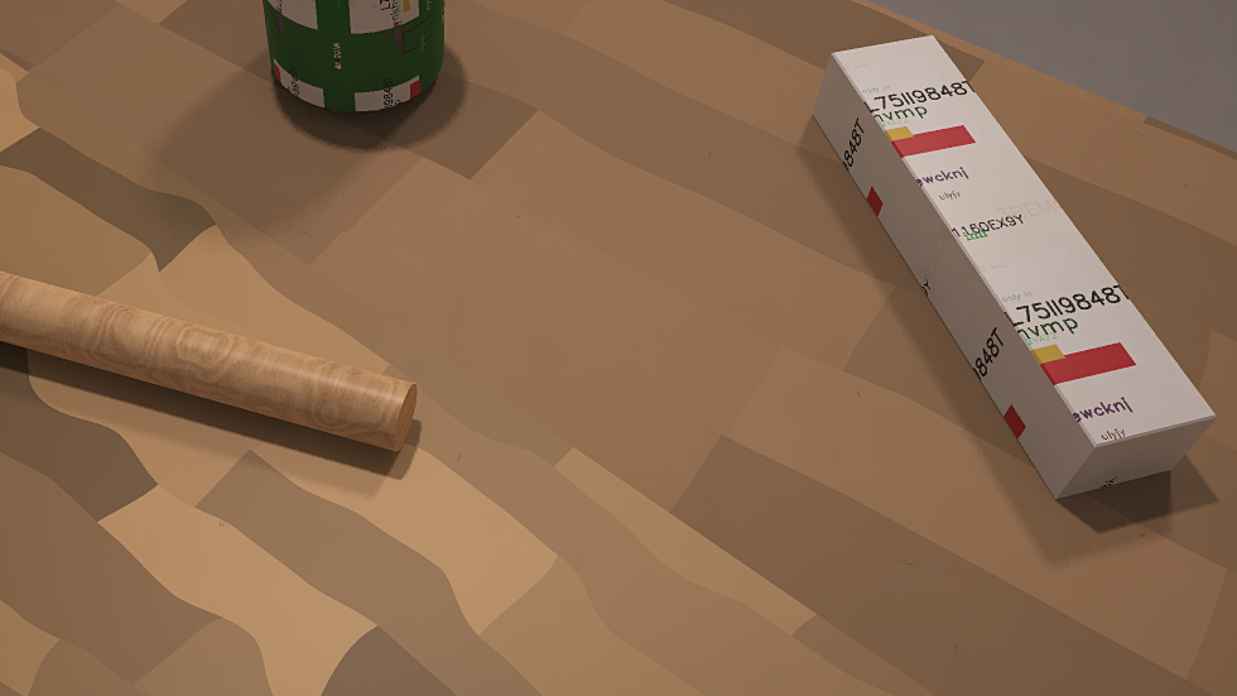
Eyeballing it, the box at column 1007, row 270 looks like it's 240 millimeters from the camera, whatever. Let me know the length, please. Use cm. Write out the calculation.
Distance from the camera ≈ 49.7 cm
Endpoints: (836, 52), (1148, 474)
Size in pixels = √((1148 − 836)² + (474 − 52)²) = 525 px
Focal length ≈ 1290 px
True size = distance from the camera × size in pixels / focal length = 49.7 × 525 / 1290 = 20.2 cm
